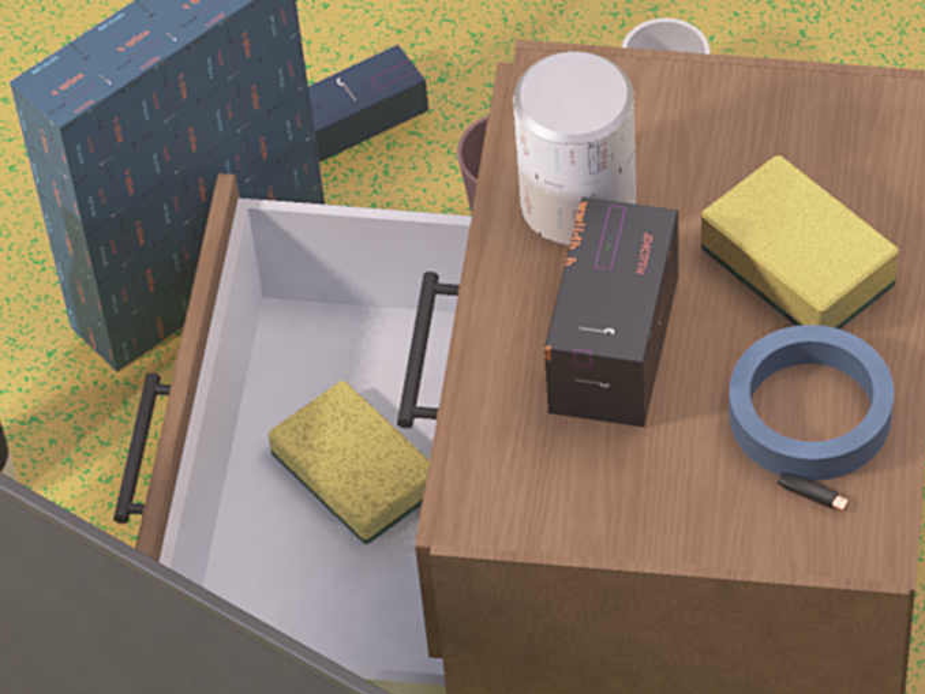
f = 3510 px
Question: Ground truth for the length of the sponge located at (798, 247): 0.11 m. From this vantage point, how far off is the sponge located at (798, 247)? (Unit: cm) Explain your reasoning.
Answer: True span = 11.0 cm (your figure)
Opposite edges: (728, 192), (869, 305)
Span in pixels = sqrt((869 - 728)^2 + (305 - 192)^2) = 181 px
Depth = focal length * true span / span in pixels = 3510 * 11.0 / 181 = 213.3 cm
